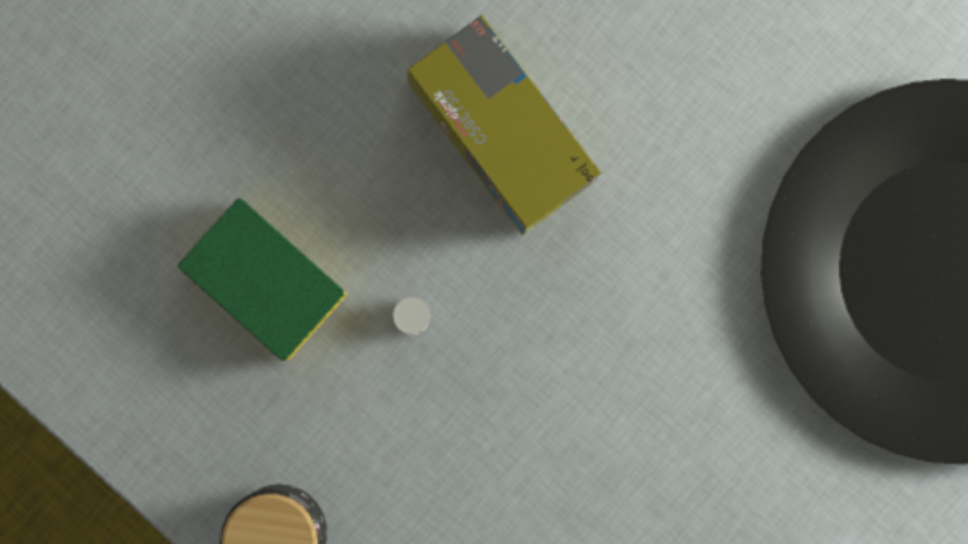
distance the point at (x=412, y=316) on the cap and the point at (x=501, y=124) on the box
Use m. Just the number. 0.15
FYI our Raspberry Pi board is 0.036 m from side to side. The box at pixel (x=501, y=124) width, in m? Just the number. 0.06
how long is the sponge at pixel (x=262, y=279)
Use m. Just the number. 0.1
